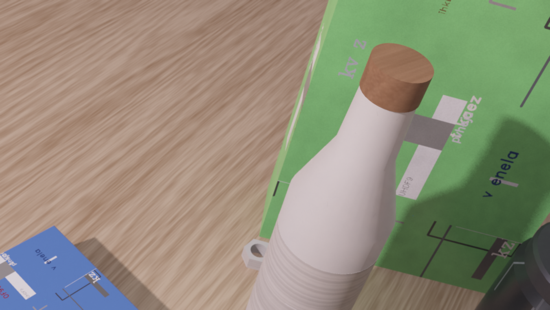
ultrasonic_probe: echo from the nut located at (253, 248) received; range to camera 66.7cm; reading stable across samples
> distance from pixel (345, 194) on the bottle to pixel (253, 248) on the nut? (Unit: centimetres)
23.2 centimetres.
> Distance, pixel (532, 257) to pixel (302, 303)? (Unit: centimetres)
17.3 centimetres.
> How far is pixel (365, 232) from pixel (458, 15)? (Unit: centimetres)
17.2 centimetres.
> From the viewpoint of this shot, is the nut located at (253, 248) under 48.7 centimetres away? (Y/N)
N.
